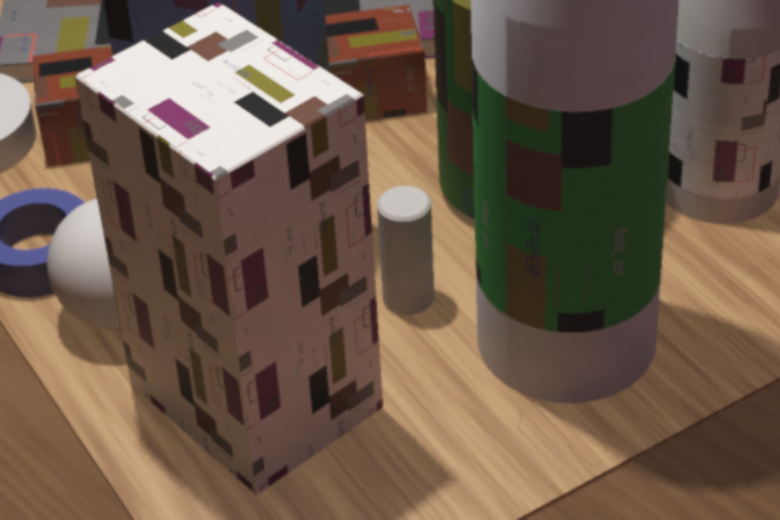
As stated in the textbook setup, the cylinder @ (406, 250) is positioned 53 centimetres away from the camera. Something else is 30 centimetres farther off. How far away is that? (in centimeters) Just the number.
83
